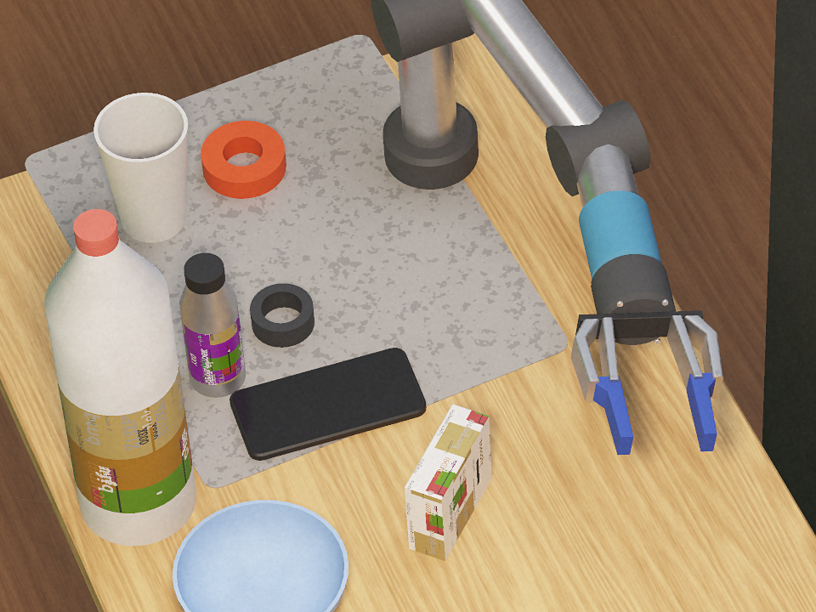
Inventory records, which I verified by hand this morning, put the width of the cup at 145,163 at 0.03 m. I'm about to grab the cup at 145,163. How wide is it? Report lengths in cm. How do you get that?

Actual size = 3.0 cm, as given
No estimate is needed, so the answer is 3.0 cm.
